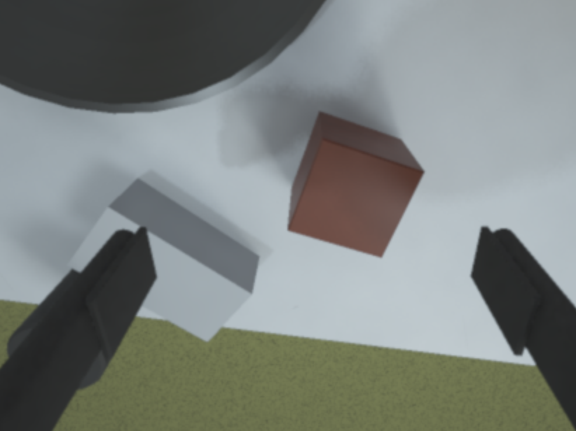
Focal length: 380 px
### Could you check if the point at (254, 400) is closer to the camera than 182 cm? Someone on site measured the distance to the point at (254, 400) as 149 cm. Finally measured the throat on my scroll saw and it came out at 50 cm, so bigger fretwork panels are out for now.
Yes.

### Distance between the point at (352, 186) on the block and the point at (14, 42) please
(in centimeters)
13 cm.

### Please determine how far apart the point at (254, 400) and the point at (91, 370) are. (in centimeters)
145 cm.

